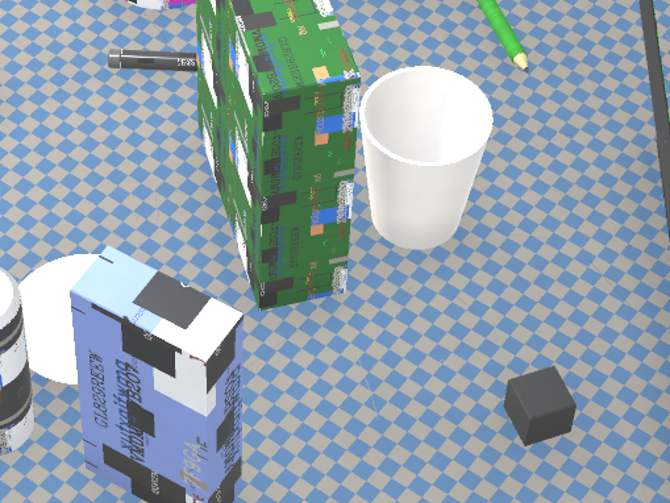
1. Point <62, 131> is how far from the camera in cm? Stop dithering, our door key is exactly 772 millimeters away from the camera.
148.4 cm.
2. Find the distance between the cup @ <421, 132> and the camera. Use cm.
143.3 cm.
